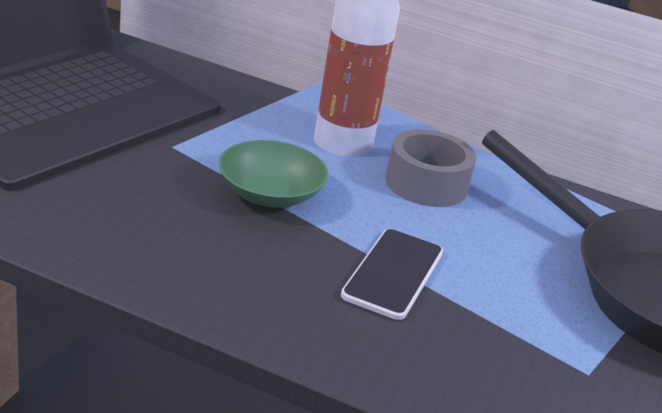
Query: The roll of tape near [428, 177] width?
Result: Just about 9.8 centimeters.
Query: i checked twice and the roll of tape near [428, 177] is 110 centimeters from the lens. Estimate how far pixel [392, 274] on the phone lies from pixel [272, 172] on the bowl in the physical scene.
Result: Straight line: 21.5 centimeters.
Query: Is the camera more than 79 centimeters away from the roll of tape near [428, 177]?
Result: yep
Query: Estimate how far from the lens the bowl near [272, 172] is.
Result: Depth: 112 centimeters.
